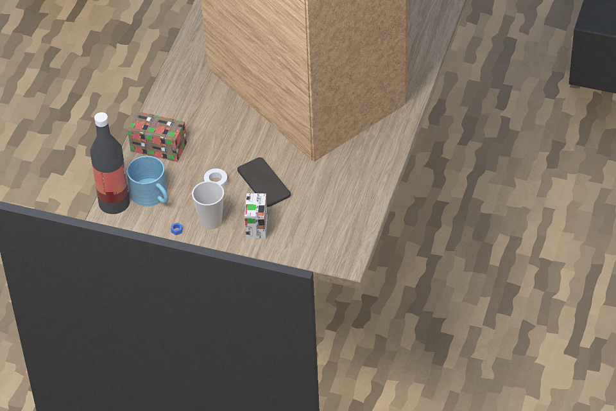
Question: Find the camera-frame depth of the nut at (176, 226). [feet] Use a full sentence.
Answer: Seen from the camera, the nut at (176, 226) lies at a depth of 16 feet.

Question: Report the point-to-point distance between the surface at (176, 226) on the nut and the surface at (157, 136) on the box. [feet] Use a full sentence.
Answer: The 3D distance between the surface at (176, 226) on the nut and the surface at (157, 136) on the box comes to 0.8 feet.

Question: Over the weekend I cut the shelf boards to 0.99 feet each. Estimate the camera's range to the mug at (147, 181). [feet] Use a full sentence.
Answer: The camera sees the mug at (147, 181) at a depth of 16.3 feet.

